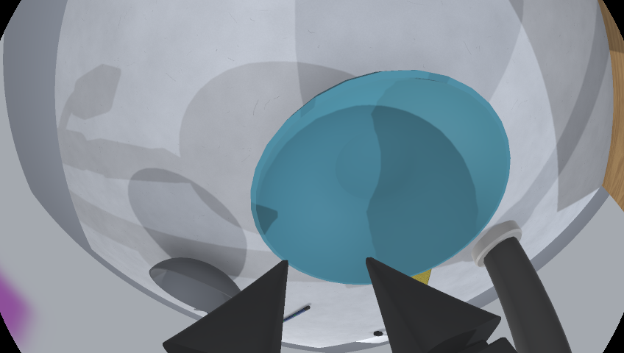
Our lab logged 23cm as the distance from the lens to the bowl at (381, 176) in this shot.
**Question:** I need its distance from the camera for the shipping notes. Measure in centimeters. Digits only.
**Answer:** 23

